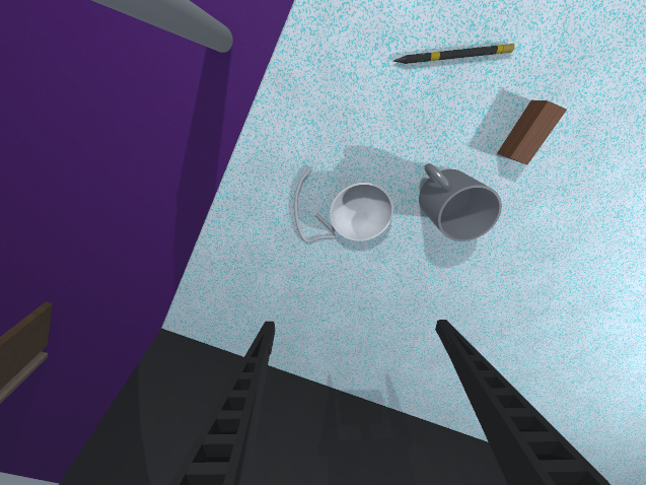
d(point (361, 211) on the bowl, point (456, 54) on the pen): 229 millimeters
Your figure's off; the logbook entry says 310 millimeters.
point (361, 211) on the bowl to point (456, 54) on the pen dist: 310 millimeters
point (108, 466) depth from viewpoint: 576 millimeters
